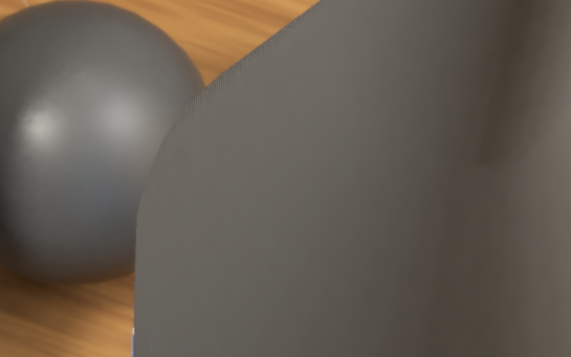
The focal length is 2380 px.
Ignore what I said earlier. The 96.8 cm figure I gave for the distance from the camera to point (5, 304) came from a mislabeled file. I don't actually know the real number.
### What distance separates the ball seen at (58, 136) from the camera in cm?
48.5

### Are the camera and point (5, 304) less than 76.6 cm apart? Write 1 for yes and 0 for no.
1

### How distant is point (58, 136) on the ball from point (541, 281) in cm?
20.5

